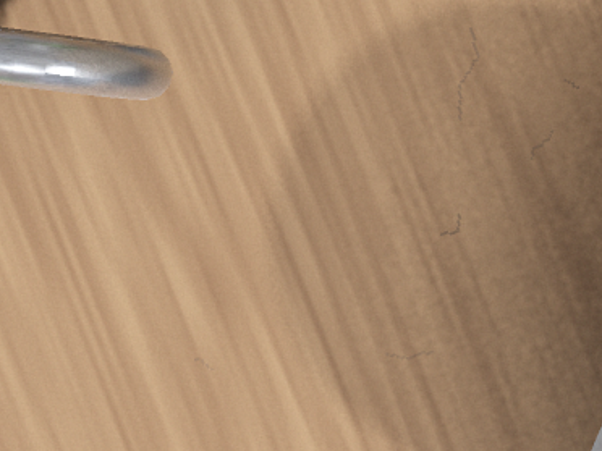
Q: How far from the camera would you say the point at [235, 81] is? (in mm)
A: 1034 millimeters.
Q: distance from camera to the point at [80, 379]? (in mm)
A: 1036 millimeters.
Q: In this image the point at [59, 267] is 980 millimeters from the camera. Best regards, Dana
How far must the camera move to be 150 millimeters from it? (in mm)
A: 830 millimeters.
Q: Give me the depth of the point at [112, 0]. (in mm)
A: 978 millimeters.
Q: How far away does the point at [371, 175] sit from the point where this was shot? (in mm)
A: 980 millimeters.
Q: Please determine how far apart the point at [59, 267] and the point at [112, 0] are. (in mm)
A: 52 millimeters.
